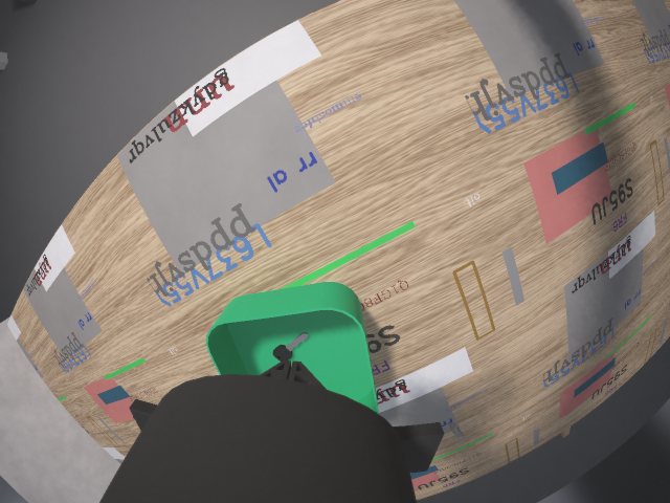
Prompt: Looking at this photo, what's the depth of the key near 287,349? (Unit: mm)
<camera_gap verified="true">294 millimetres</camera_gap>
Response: 294

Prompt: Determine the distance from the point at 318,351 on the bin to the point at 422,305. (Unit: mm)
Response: 121

